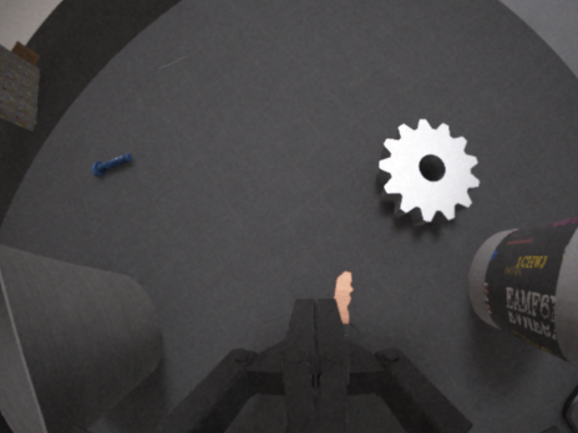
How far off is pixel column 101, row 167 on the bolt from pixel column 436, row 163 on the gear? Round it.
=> 18 centimetres
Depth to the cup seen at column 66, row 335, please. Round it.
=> 6 centimetres
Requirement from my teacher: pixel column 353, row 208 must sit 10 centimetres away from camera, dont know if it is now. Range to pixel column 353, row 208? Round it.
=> 11 centimetres
